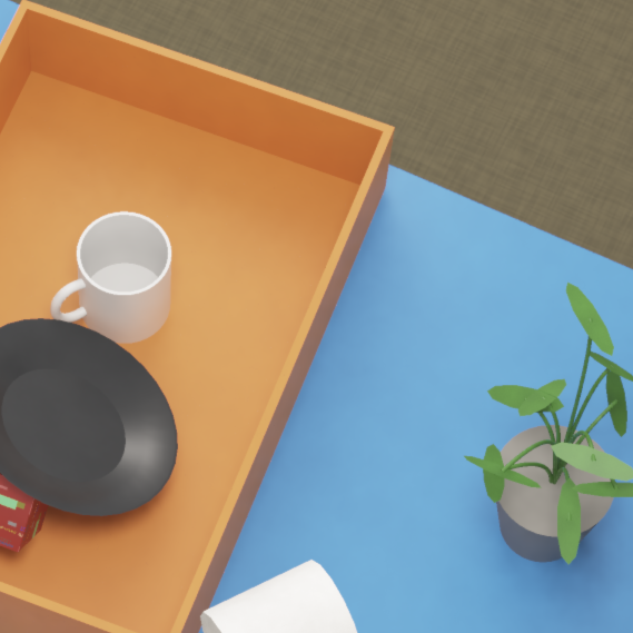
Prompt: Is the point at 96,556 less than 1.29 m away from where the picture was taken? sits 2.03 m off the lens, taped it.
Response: no

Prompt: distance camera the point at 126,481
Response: 2.01 m.

